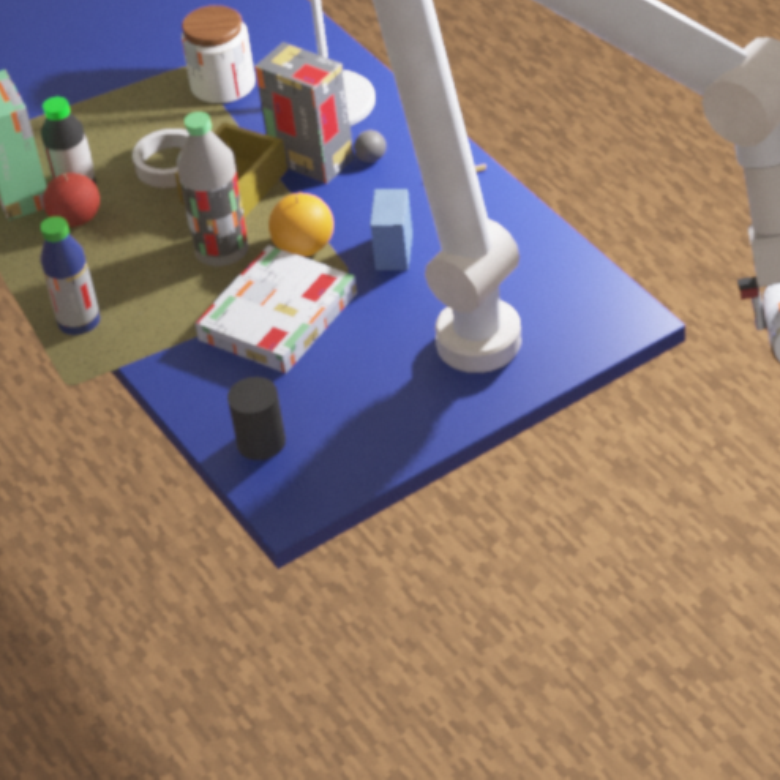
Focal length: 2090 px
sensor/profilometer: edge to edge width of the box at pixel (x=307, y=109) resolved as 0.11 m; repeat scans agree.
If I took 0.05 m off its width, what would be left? That would be 0.06 m.
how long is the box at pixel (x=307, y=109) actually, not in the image It's 0.17 m long.
